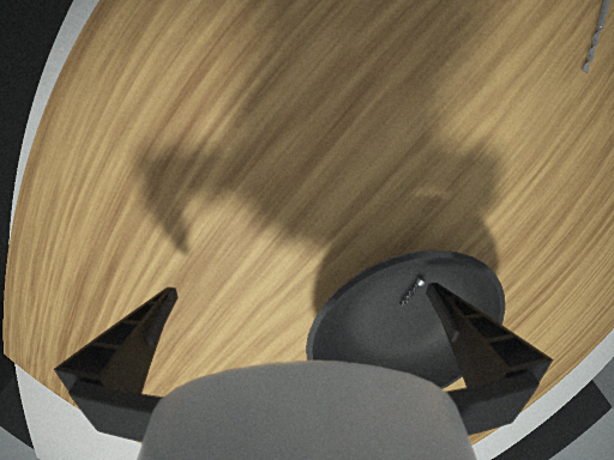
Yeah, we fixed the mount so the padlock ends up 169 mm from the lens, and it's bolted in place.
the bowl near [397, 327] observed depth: 162 mm
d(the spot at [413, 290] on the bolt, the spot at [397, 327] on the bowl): 27 mm
